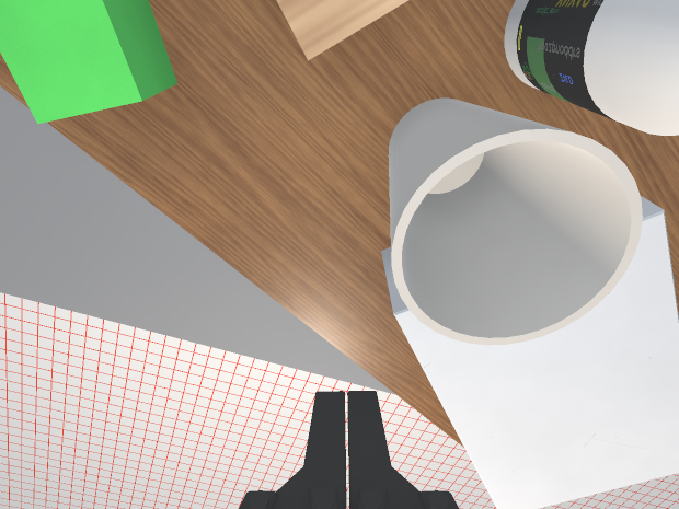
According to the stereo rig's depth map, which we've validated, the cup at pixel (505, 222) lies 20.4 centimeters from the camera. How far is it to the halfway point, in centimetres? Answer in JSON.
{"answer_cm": 10.2}
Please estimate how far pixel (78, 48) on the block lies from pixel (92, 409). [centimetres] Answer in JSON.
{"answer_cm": 139.3}
